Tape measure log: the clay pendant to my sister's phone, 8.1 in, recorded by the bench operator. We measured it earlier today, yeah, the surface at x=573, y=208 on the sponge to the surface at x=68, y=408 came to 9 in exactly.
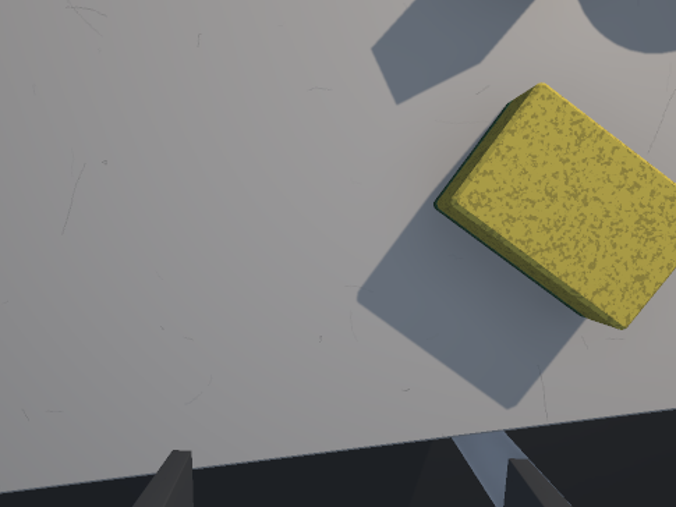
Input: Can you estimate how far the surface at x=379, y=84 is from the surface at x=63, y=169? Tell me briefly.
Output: 5.5 in
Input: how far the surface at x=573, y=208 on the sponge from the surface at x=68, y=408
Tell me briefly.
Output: 9 in
